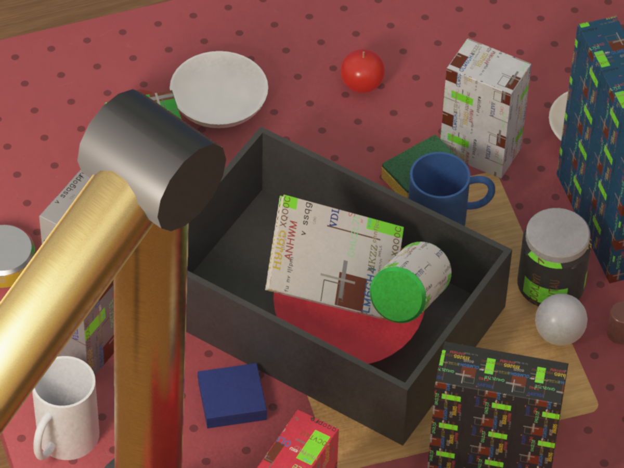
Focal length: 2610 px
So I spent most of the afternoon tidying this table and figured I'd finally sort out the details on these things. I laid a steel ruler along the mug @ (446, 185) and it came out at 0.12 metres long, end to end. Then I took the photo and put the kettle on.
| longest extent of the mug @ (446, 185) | 0.12 metres. |
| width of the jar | 0.09 metres. |
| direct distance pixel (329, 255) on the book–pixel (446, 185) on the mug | 0.28 metres. |
